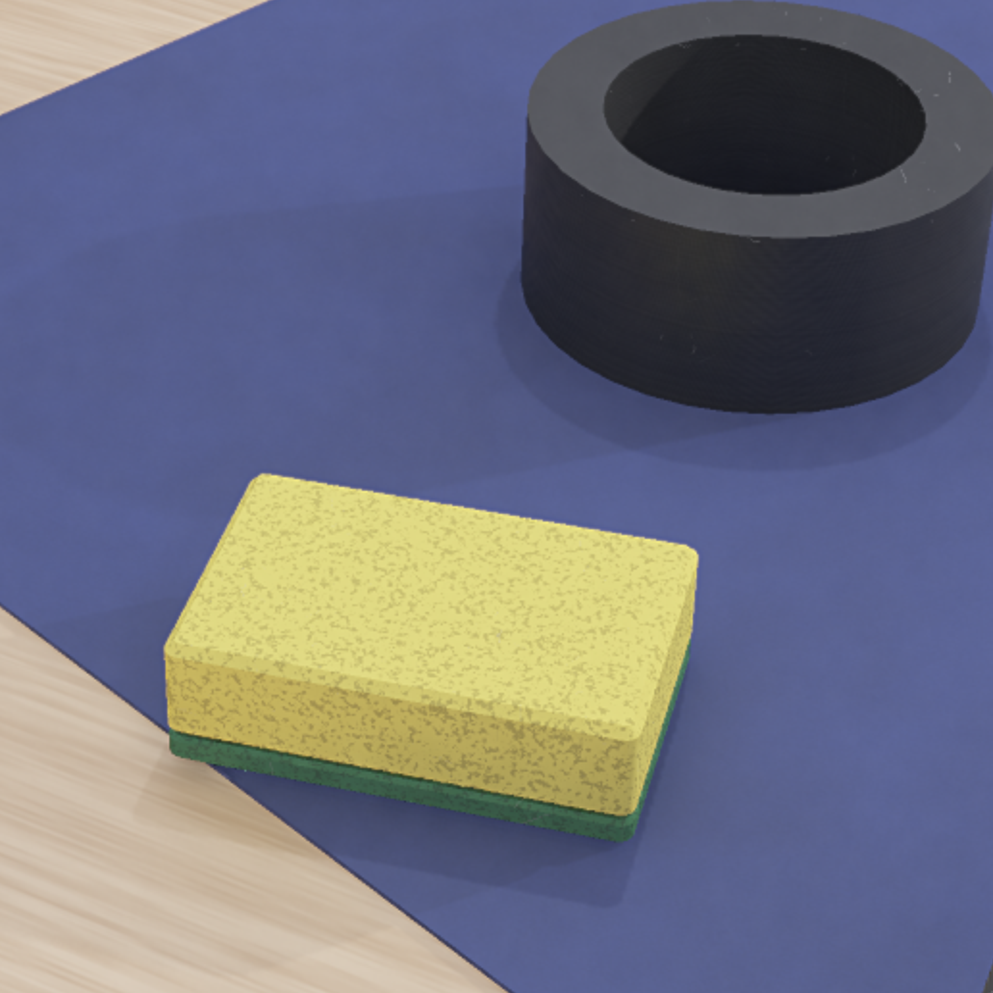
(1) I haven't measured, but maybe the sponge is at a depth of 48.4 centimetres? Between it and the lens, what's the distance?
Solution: In camera coordinates, the sponge has a depth of 59.9 centimetres.
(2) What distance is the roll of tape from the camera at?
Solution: The z-distance from the camera to the roll of tape is 68.9 centimetres.
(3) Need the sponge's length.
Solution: The overall length of the sponge works out to 9.8 centimetres.
